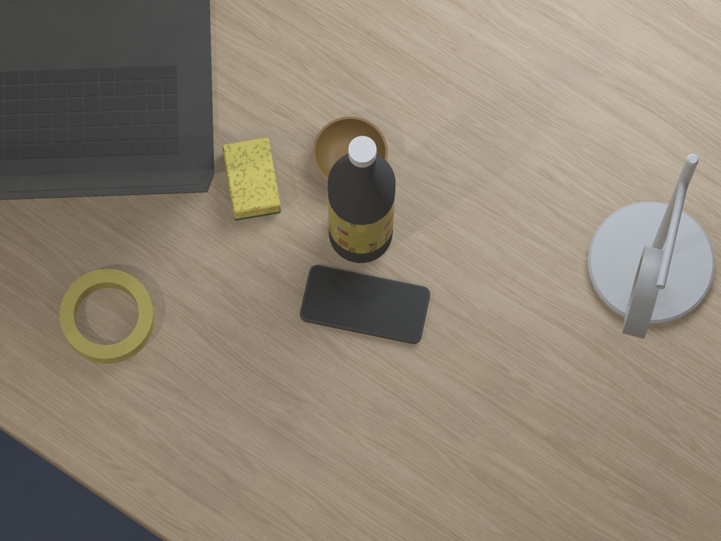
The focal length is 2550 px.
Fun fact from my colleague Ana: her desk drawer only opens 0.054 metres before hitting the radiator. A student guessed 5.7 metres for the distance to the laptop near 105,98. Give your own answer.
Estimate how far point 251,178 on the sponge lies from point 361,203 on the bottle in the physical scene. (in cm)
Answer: Straight-line distance, point 361,203 on the bottle to point 251,178 on the sponge: 23 centimeters.
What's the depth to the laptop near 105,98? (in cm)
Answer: The laptop near 105,98 is at a depth of 305 centimeters.
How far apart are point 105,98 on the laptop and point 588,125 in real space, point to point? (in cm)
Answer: Point 105,98 on the laptop and point 588,125 are 58 centimeters apart.
